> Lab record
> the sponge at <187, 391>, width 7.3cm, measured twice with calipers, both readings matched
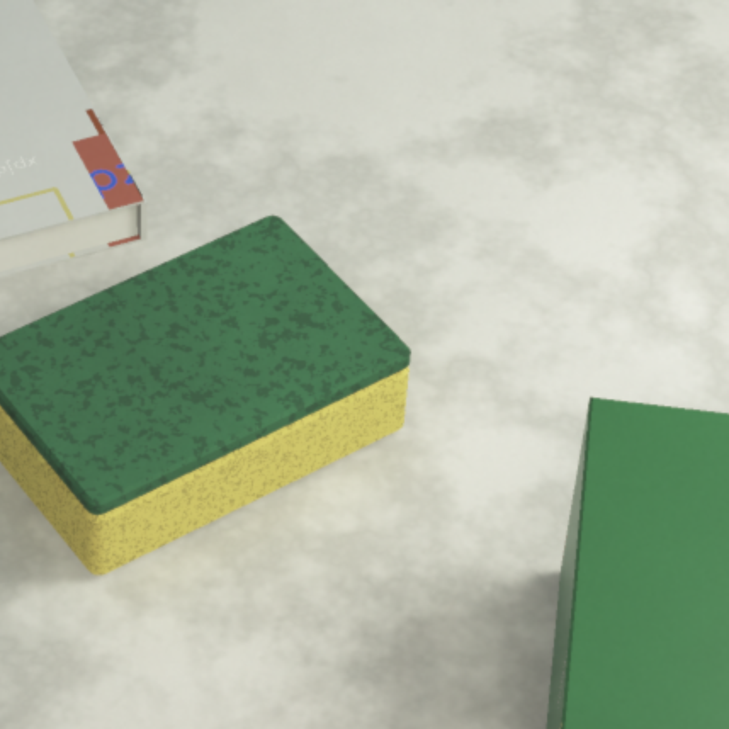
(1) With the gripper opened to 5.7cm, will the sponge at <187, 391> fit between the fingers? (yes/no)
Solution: No
